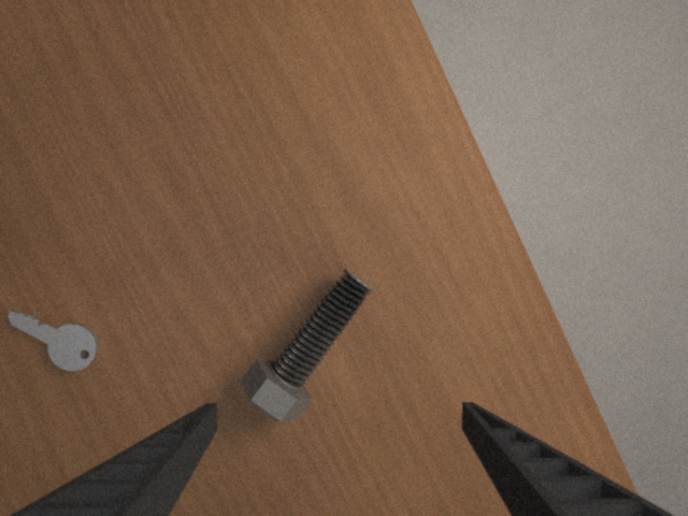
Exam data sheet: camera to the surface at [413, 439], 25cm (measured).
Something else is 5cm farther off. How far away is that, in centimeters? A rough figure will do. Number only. 30
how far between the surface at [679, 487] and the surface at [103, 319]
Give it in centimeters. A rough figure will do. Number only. 125
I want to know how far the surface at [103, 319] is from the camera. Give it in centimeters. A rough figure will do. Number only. 24
